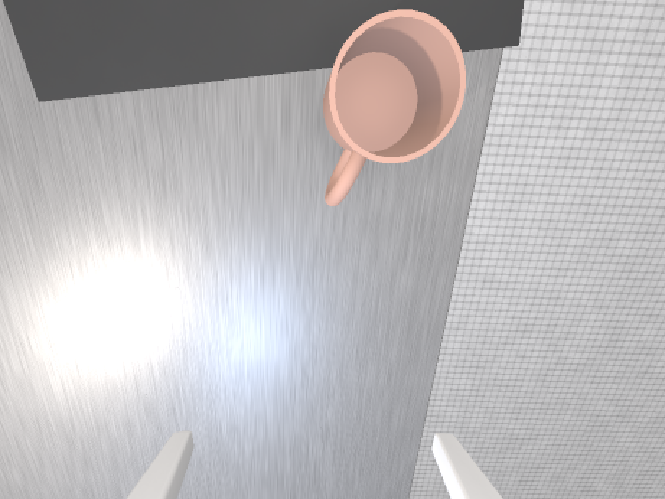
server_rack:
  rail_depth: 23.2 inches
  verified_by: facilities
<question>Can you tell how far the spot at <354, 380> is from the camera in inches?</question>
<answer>13.2 inches</answer>
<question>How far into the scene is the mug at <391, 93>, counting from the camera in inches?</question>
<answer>10.2 inches</answer>
